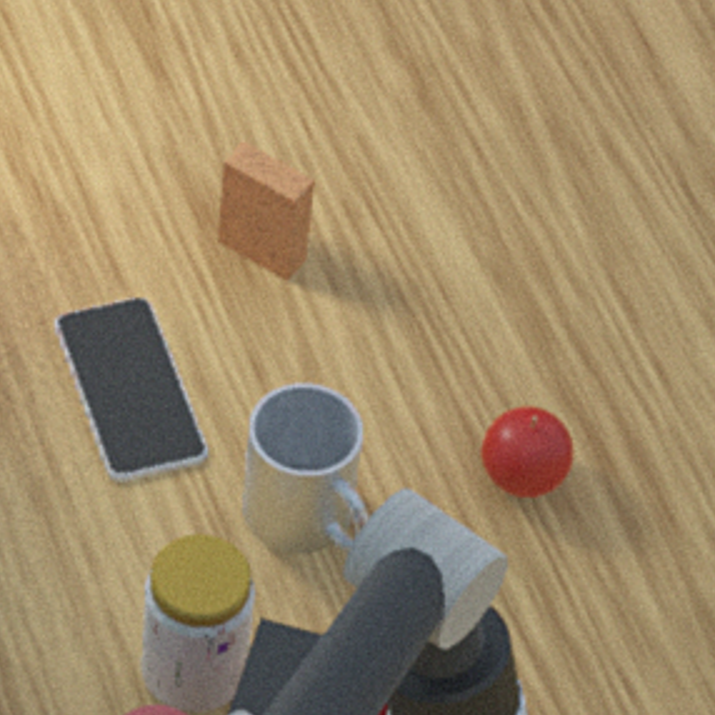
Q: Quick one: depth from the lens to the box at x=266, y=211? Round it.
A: 234 cm
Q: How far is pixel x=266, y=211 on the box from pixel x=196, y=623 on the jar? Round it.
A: 39 cm
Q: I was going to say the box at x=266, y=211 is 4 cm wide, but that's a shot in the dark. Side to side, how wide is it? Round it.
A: 7 cm
